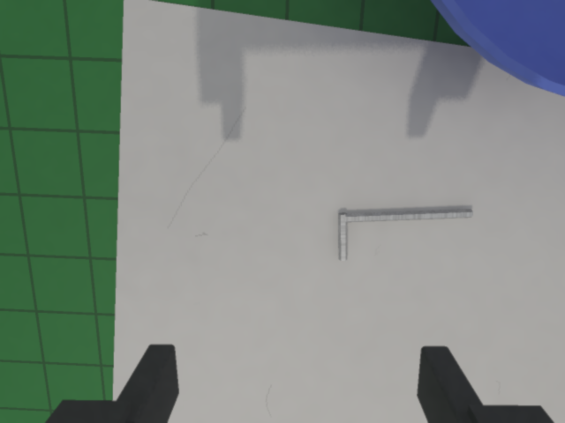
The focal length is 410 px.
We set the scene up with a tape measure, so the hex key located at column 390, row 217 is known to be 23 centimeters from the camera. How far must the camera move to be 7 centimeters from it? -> 16 centimeters
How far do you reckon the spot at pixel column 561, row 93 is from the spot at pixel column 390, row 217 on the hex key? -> 10.2 centimeters
